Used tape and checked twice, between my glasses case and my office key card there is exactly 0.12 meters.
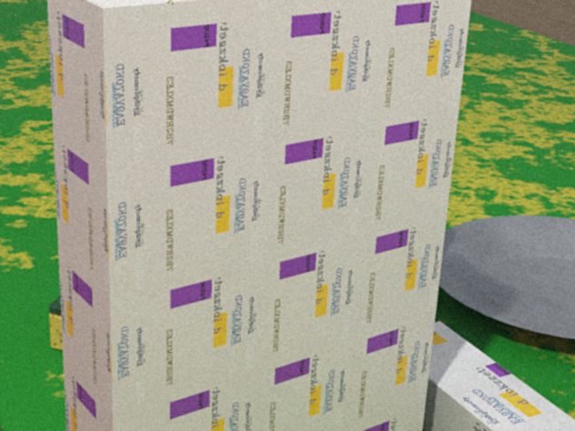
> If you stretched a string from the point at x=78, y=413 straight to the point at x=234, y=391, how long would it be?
0.078 meters
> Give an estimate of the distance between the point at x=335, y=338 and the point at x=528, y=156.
0.647 meters
